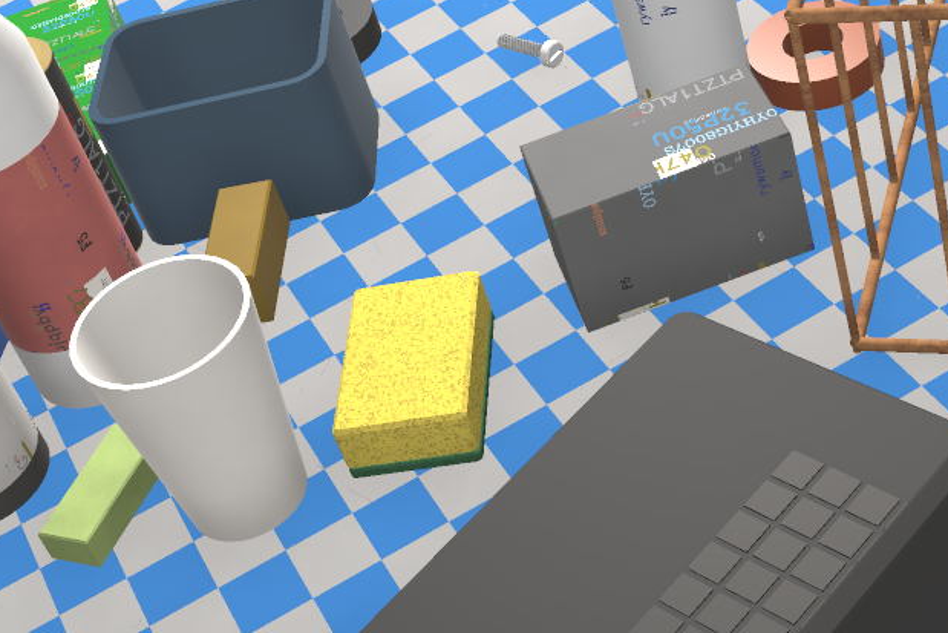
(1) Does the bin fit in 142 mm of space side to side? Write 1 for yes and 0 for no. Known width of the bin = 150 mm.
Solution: 0
